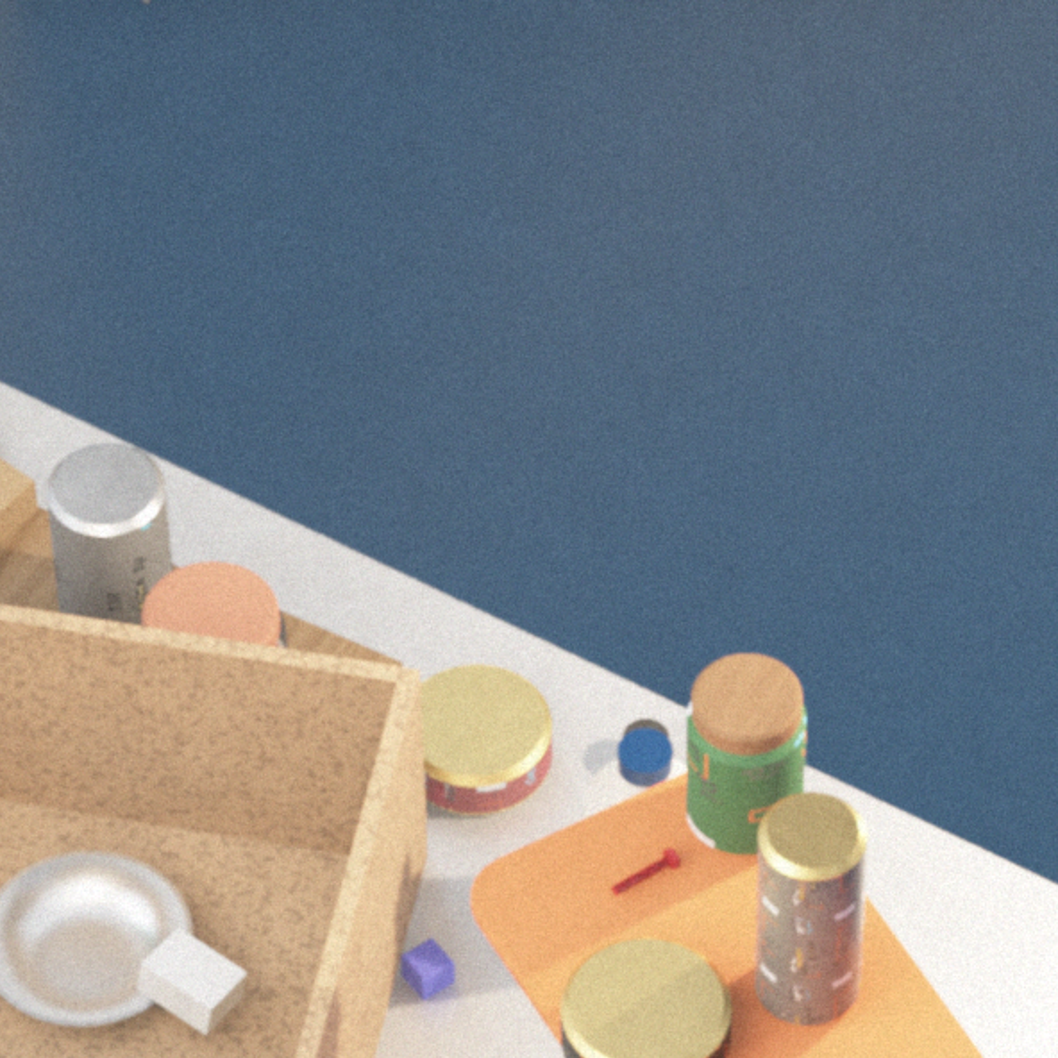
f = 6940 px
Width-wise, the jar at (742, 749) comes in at 0.06m.
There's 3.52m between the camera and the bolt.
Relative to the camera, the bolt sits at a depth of 3.52m.
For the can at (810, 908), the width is 0.05m.
